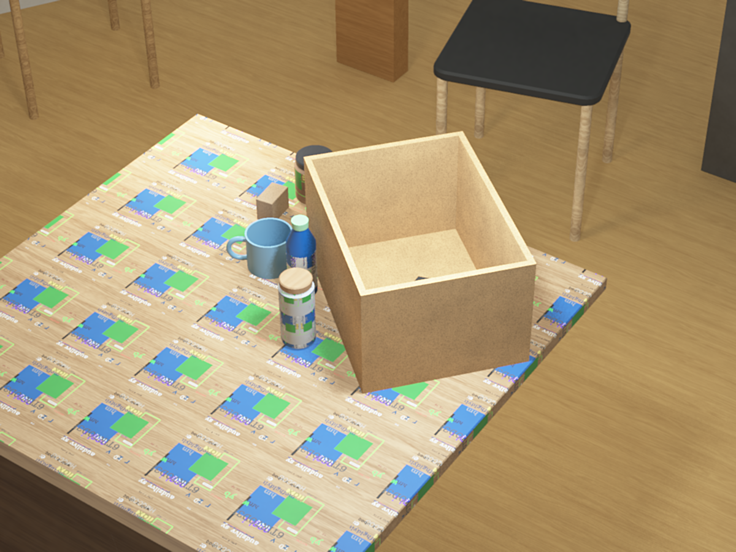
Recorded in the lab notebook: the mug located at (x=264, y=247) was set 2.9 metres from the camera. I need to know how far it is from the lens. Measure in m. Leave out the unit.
2.9
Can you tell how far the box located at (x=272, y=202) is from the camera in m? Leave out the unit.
3.05
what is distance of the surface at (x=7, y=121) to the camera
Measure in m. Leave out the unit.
4.72
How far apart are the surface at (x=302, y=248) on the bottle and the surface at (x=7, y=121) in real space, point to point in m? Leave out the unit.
2.15
